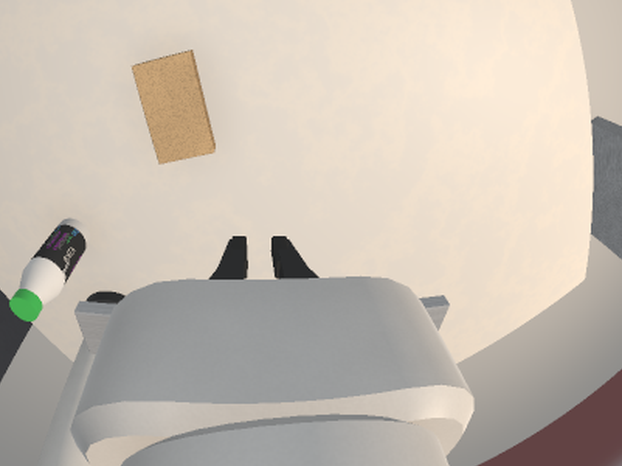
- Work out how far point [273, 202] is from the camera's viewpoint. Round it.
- 38 centimeters
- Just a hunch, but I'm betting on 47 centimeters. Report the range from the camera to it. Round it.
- 38 centimeters
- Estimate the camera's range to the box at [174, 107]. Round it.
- 29 centimeters
